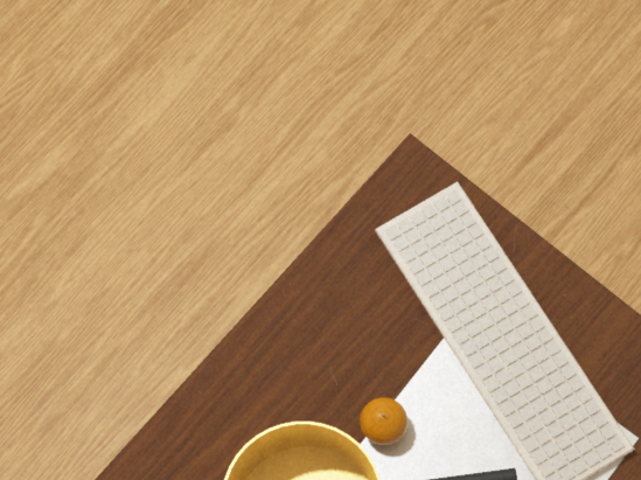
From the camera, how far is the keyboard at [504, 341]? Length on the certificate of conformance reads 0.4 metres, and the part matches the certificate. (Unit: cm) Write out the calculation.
Real size = 40.0 cm, as given
Endpoints: (417, 204), (591, 474)
Size in the image = √((591 − 417)² + (474 − 204)²) = 321 px
Focal length ≈ 1880 px
Depth = focal length × real size / size in the image = 1880 × 40.0 / 321 = 234.3 cm
